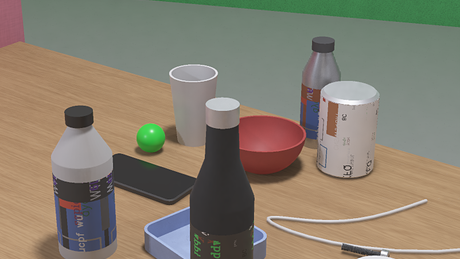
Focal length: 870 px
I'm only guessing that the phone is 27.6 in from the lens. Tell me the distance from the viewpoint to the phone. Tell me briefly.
The phone has a depth from the camera of 43.5 in.
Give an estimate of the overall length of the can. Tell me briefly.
The overall length of the can works out to 5 in.
